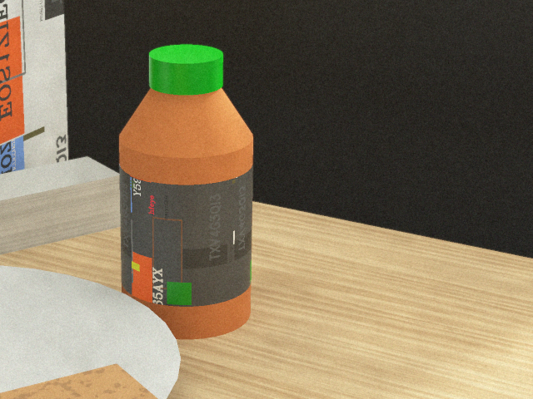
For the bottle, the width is 5.4 centimetres.
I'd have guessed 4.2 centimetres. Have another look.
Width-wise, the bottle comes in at 5.4 centimetres.
